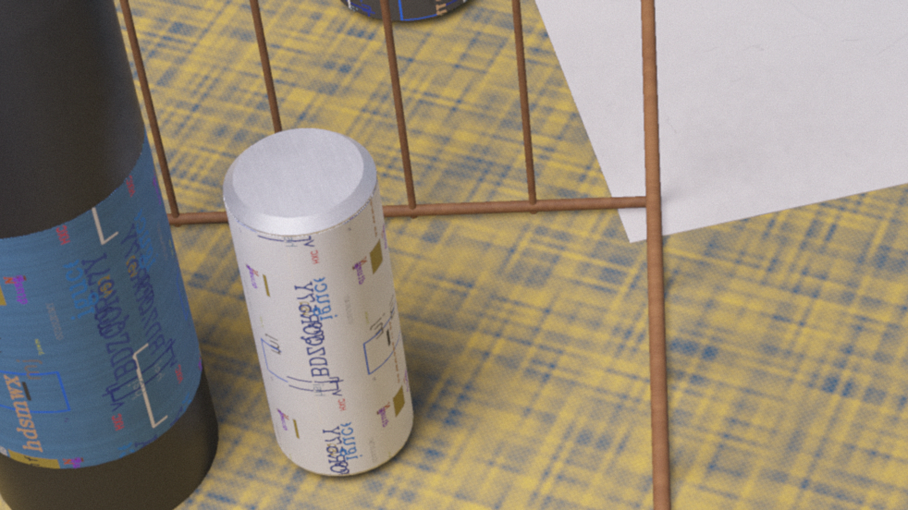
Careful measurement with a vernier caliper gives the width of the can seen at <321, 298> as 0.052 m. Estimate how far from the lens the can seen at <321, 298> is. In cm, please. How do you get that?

True size ≈ 5.2 cm, as given
Edge pixels: (250, 316), (393, 287)
Apparent size = √((393 − 250)² + (316 − 287)²) = 146 px
Focal length ≈ 2310 px
Distance = focal length × true size / apparent size = 2310 × 5.2 / 146 = 82.3 cm
